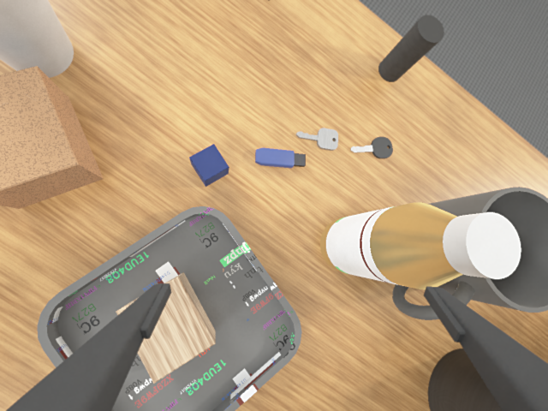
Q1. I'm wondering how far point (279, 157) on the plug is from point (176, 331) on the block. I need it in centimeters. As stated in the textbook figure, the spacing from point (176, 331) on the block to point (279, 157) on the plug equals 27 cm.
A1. 27 cm

